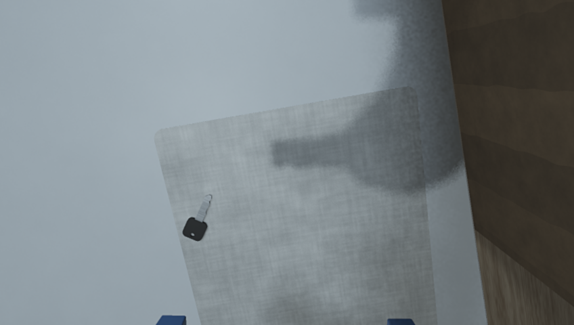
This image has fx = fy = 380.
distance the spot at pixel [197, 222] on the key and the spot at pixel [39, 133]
16.9 cm.

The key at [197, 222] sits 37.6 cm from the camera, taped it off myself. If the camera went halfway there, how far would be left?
18.8 cm.

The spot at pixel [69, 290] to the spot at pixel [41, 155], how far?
14.3 cm.

